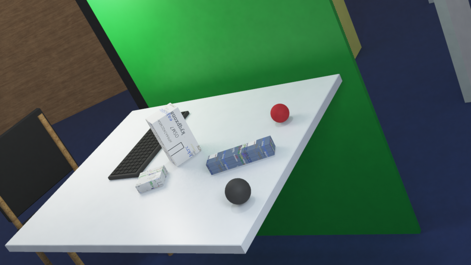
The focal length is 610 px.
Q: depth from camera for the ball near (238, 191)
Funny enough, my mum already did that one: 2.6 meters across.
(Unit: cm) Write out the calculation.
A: 2.6 meters can't be right, so I'll go by the picture.
Actual size ≈ 6.5 cm
Endpoints: (228, 182), (247, 200)
Size in pixels = √((247 - 228)² + (200 - 182)²) = 26 px
Distance from the camera = focal length × actual size / size in pixels = 610 × 6.5 / 26 = 152.5 cm
